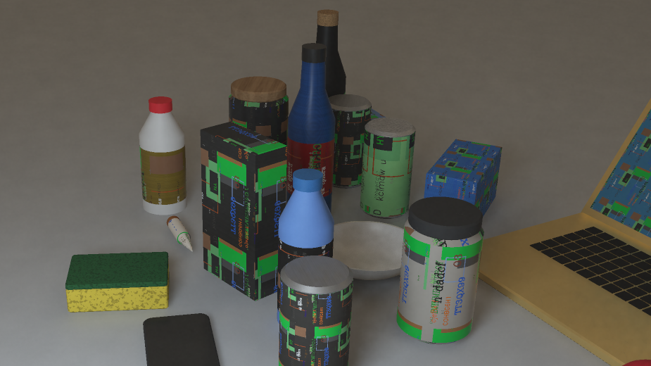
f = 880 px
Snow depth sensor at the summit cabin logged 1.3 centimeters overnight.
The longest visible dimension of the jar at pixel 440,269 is 15 centimeters.
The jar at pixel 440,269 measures 8 centimeters across.
